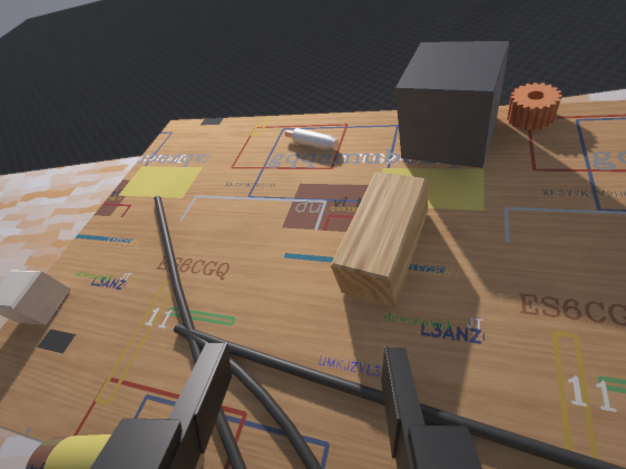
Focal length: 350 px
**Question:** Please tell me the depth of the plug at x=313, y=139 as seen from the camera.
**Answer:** 26.3 centimeters

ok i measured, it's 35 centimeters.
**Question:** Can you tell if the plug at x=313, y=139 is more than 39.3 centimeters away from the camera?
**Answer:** Nope

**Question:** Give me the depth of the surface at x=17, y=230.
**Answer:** 41.1 centimeters

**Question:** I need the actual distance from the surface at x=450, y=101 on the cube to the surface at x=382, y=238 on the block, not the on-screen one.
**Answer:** 12.1 centimeters

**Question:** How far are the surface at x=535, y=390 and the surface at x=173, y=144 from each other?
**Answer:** 43.4 centimeters

